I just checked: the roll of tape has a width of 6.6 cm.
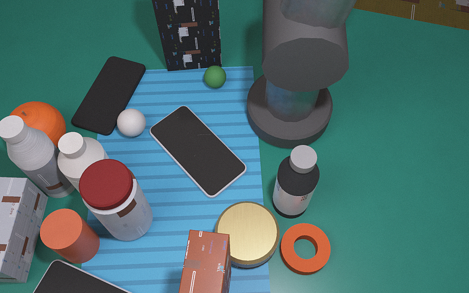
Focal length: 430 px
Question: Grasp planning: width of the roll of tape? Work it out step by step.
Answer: Real size ≈ 6.6 cm (as stated)
Answer: 6.6 cm
